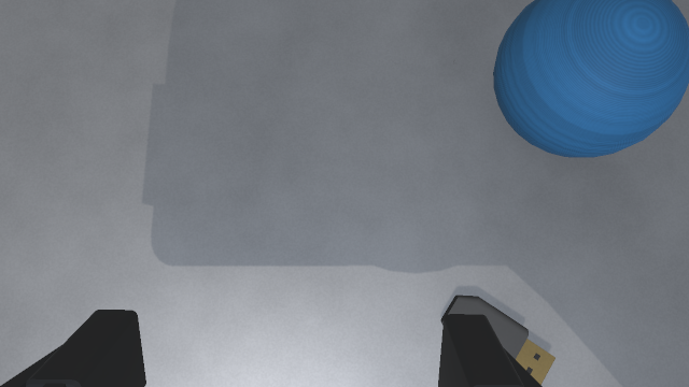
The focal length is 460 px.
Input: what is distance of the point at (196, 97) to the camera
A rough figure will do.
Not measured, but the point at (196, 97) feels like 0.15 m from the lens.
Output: About 0.17 m from the camera.
